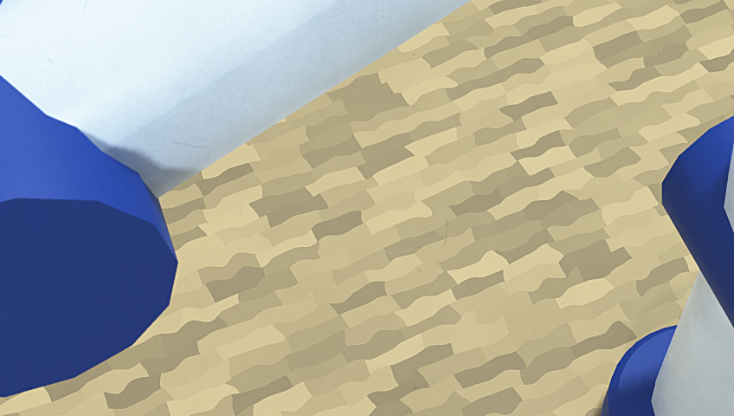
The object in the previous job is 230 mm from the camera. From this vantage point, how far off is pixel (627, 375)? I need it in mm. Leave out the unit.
674
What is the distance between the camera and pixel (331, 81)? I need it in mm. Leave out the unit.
306
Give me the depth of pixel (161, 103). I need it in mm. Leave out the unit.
290
